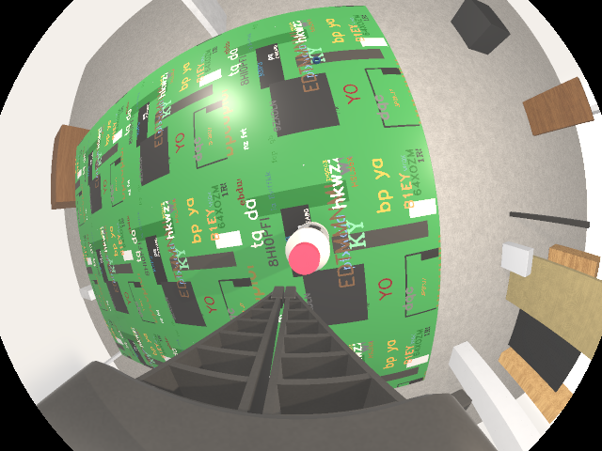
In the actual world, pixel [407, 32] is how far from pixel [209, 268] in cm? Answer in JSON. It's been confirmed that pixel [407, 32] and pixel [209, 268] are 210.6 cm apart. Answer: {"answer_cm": 210.6}
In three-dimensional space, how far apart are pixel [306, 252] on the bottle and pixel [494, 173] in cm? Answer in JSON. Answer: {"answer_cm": 177.1}
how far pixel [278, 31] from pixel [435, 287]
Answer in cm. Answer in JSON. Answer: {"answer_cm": 56.6}
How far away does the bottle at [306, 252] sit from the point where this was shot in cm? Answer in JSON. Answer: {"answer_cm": 18.7}
